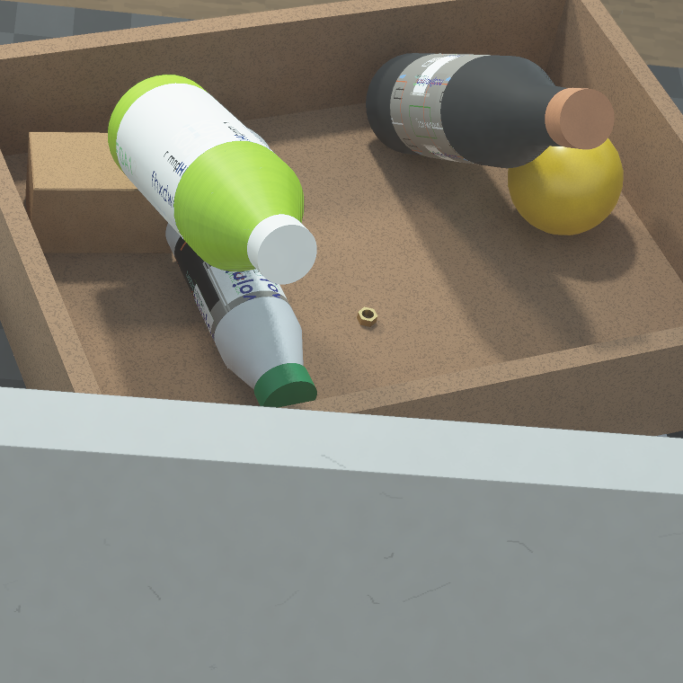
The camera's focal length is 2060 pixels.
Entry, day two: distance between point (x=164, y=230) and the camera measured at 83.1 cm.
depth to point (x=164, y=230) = 83.1 cm
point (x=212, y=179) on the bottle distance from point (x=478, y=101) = 12.9 cm
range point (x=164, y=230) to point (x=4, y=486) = 44 cm
